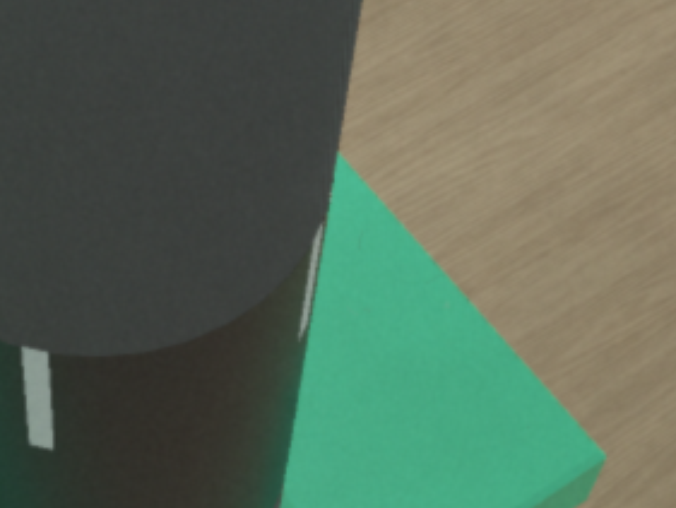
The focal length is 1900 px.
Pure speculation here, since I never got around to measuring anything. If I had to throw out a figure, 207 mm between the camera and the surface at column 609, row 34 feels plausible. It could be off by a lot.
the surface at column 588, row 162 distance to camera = 1546 mm
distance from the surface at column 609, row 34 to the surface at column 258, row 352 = 1309 mm
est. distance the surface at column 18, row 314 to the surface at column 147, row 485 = 67 mm
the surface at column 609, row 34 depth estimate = 1621 mm
